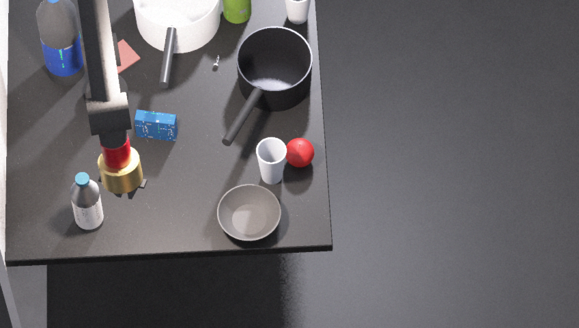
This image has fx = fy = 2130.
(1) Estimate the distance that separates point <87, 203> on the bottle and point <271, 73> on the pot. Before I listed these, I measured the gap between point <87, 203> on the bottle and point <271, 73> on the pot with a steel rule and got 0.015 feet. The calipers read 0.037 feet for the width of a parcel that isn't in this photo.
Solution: 0.015 feet can't be right. It looks like about 1.9 feet.
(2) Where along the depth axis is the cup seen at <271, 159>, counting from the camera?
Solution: around 15.4 feet
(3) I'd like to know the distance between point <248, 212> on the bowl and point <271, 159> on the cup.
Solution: around 0.4 feet
